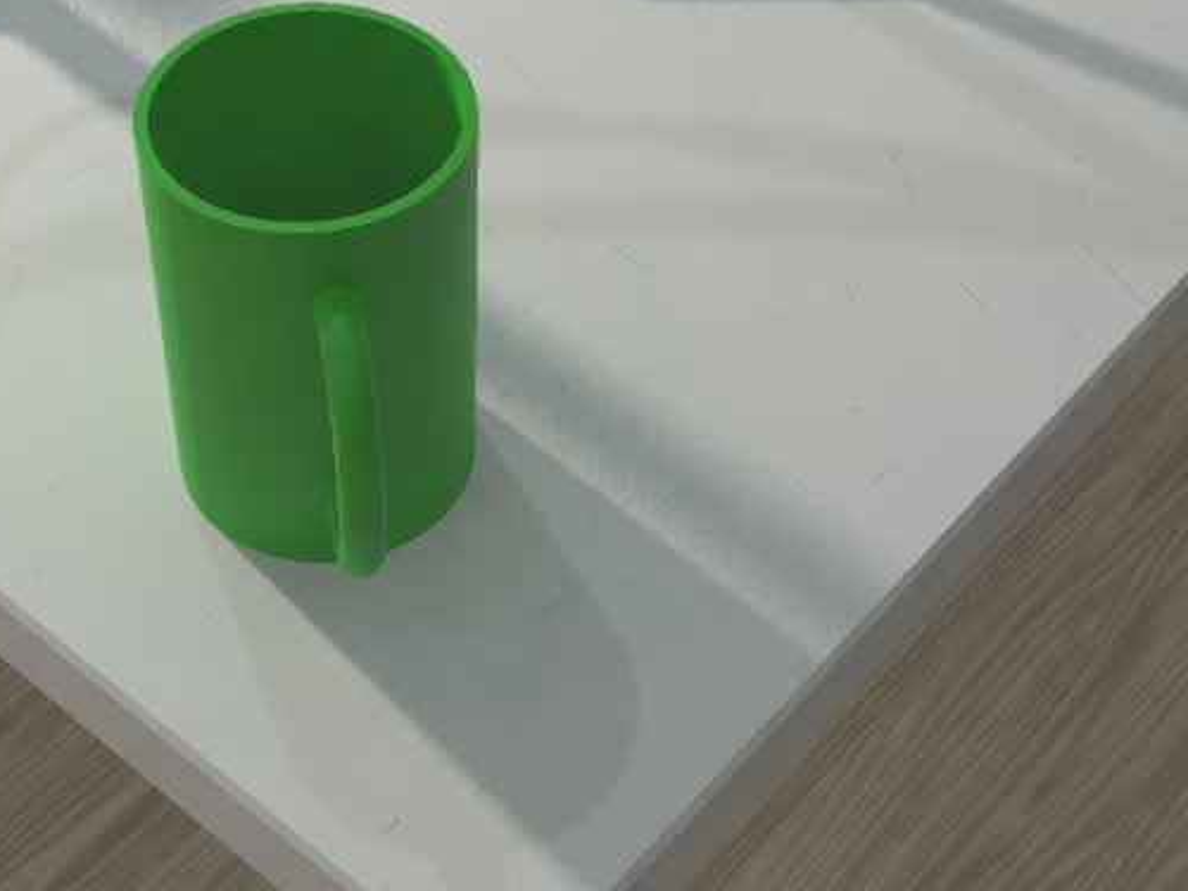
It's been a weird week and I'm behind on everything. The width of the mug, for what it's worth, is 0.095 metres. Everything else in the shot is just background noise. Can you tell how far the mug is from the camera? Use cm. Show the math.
Physical size = 9.5 cm (your figure)
Edges: (155, 289), (476, 289)
Apparent size = 476 − 155 = 321 px
Focal length ≈ 2290 px
Distance = focal length × physical size / apparent size = 2290 × 9.5 / 321 = 67.8 cm
